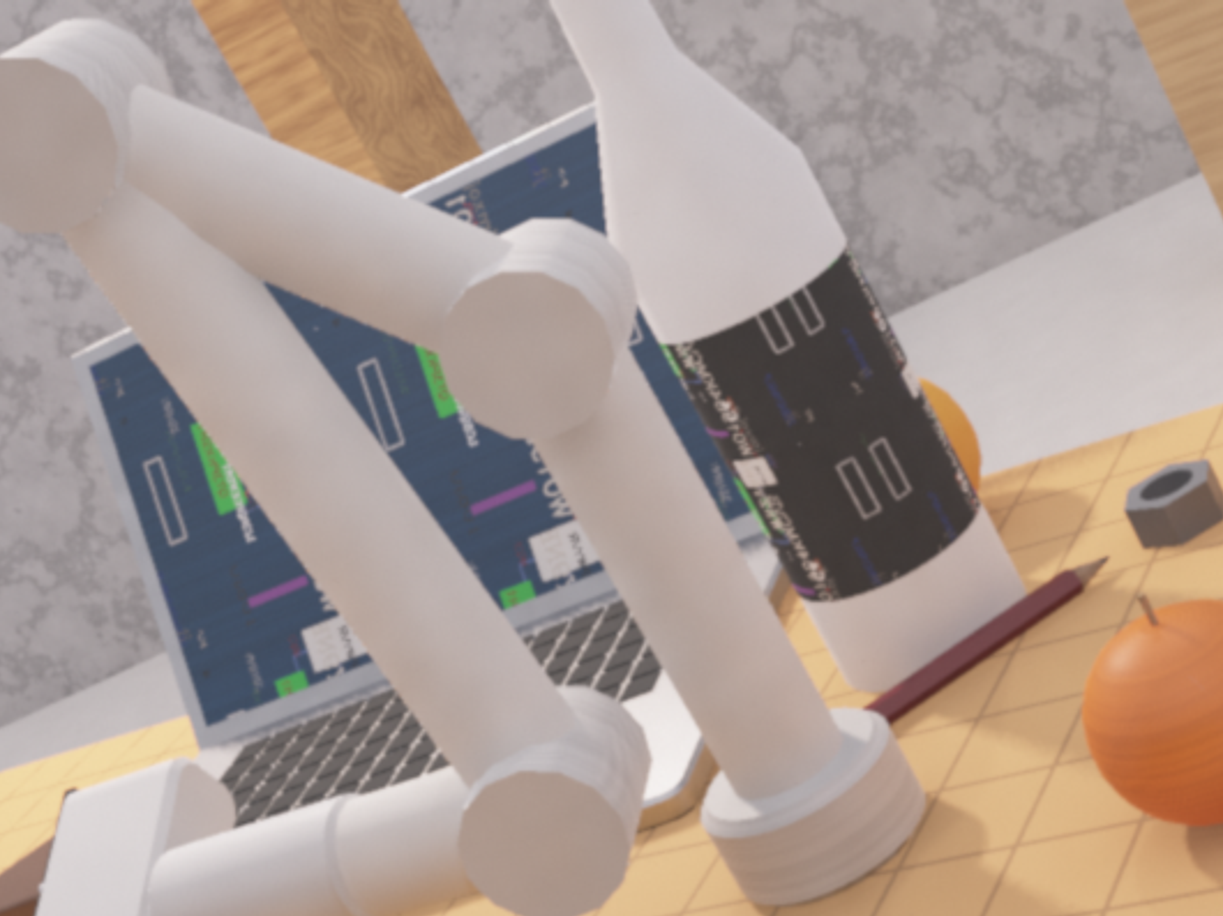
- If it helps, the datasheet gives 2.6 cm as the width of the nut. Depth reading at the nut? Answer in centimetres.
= 65.1
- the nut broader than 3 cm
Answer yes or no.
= No
